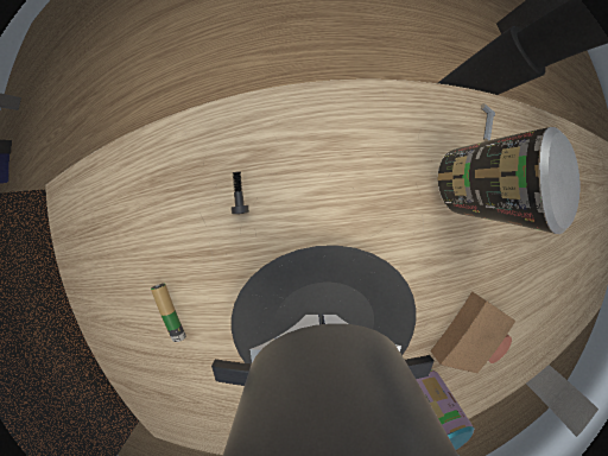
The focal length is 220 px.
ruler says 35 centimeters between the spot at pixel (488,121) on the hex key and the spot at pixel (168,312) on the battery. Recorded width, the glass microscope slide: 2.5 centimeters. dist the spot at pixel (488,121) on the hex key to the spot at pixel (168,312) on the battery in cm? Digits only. 35
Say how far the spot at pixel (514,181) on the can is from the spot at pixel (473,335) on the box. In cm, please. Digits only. 16.2
